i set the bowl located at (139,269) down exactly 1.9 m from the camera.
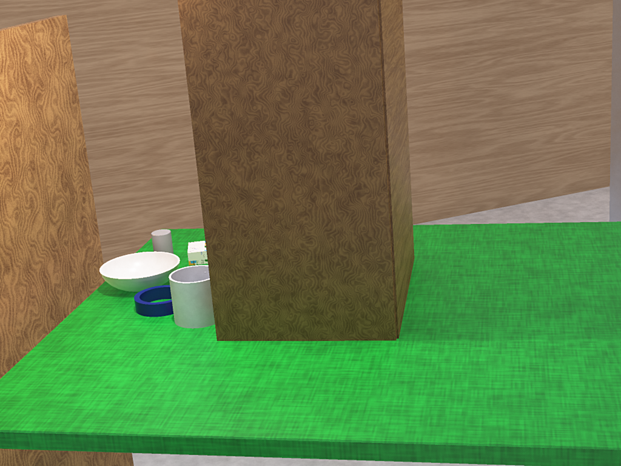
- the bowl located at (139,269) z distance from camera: 1.9 m.
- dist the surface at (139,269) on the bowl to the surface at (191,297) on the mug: 0.3 m.
